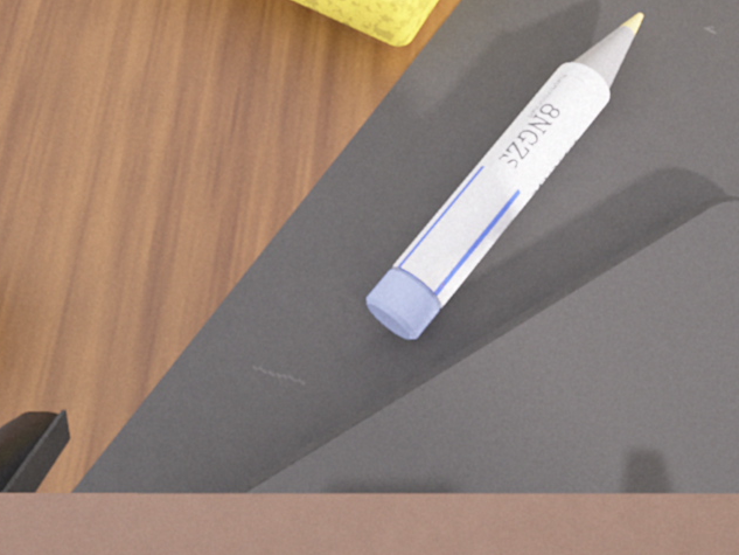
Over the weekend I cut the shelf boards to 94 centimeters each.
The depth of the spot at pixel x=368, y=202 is 16 centimeters.
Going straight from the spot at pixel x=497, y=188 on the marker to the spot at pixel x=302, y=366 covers 6 centimeters.
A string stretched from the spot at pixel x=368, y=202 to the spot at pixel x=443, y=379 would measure 5 centimeters.
